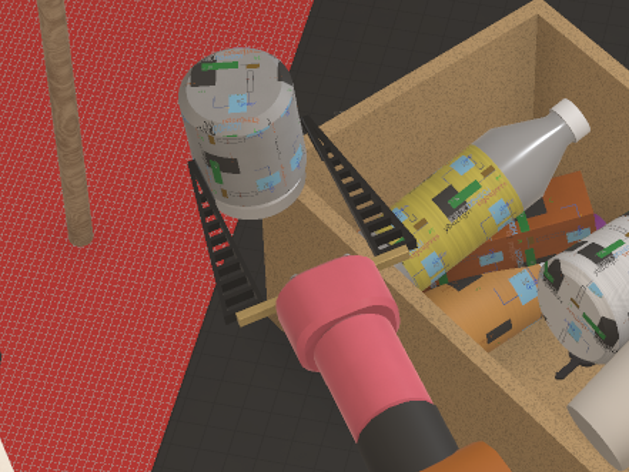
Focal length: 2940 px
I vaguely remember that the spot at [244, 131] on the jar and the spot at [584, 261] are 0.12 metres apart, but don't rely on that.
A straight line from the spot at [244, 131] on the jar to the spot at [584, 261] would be 0.29 metres long.
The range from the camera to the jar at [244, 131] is 1.81 metres.
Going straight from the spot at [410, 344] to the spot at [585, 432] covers 0.13 metres.
